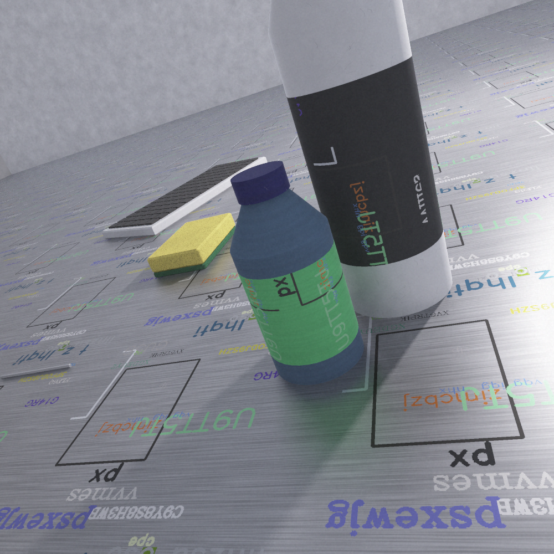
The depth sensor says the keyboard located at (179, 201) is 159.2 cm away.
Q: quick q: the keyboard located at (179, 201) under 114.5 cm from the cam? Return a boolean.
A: false
